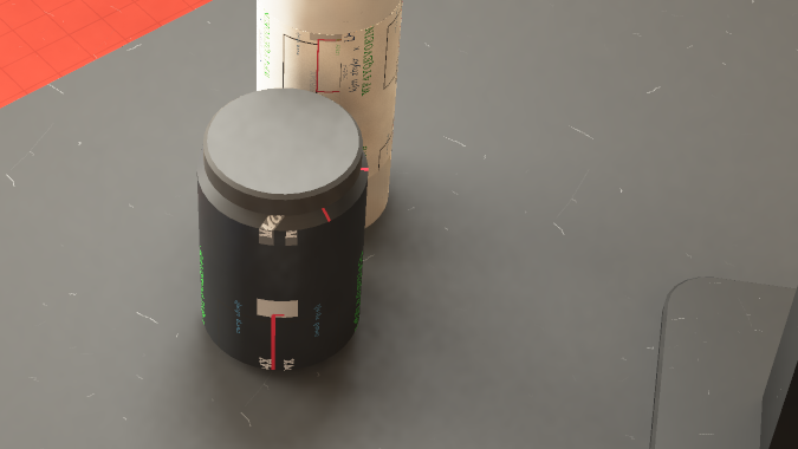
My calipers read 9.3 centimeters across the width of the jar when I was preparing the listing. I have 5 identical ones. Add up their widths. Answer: 46.5 centimeters
